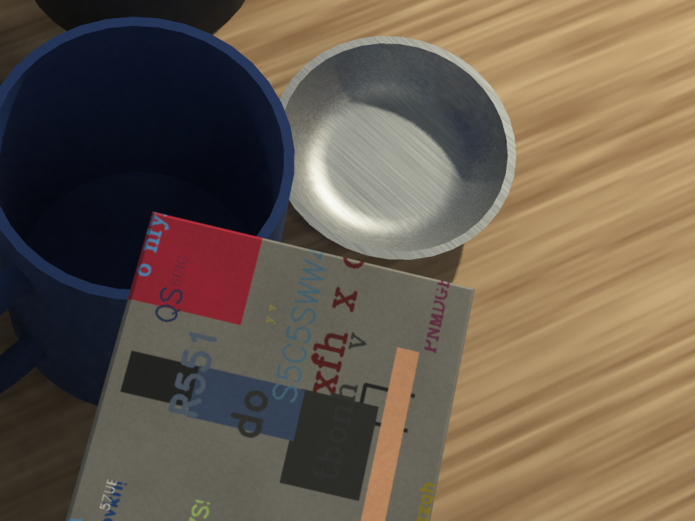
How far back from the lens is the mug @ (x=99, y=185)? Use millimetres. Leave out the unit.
577
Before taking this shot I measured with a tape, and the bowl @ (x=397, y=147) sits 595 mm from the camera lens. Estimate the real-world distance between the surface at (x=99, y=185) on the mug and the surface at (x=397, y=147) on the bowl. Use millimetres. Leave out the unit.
105
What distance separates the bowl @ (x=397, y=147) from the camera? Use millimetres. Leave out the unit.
595
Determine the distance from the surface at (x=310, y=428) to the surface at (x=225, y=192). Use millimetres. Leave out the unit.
249
